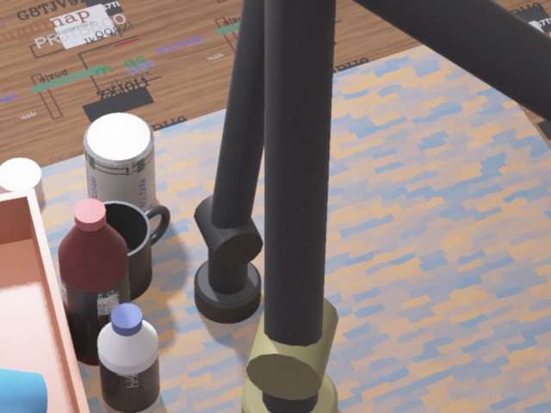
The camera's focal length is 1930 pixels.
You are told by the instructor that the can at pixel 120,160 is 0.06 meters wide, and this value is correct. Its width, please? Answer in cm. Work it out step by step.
Physical span = 6.0 cm (given)
So the width is 6.0 cm.
